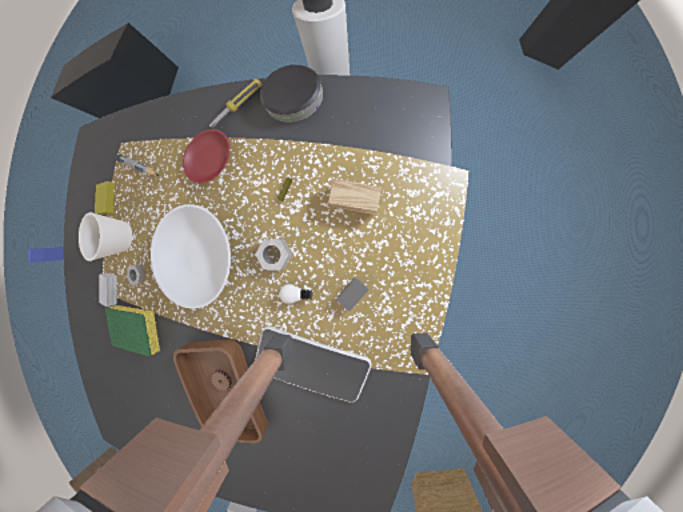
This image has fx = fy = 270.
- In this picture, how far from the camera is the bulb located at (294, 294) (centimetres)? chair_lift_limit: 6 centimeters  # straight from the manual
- approximately 32.7 centimeters
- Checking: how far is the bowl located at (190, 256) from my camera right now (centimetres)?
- approximately 35.2 centimeters
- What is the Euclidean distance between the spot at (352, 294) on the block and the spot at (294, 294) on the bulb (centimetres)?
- approximately 7.3 centimeters
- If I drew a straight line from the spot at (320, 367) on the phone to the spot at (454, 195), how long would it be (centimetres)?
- approximately 29.7 centimeters
